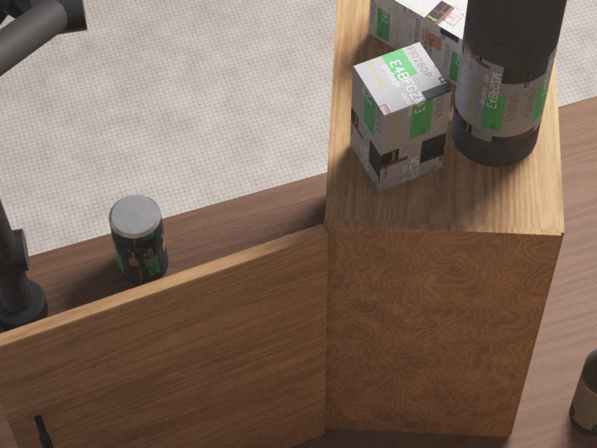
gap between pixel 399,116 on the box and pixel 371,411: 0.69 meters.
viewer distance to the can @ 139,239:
2.42 meters.
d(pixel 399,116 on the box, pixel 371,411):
0.69 meters.
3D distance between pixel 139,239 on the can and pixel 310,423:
0.42 meters.
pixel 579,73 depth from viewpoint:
4.07 meters.
